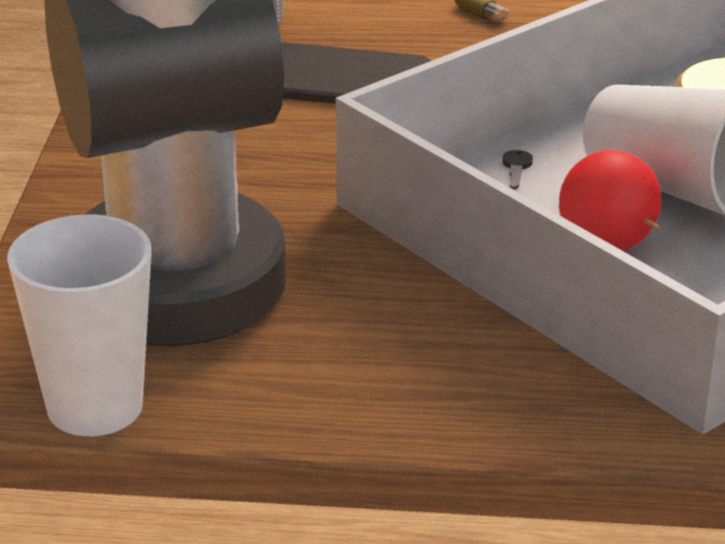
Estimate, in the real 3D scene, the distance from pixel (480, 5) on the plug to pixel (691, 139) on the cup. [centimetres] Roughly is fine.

Approximately 33 centimeters

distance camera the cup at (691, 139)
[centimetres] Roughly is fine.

Approximately 106 centimeters

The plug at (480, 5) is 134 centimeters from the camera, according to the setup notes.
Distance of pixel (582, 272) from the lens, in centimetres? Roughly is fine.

Approximately 96 centimeters

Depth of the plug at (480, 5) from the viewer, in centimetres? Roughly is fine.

134 centimeters

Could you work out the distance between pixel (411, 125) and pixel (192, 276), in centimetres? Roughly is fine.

Approximately 21 centimeters

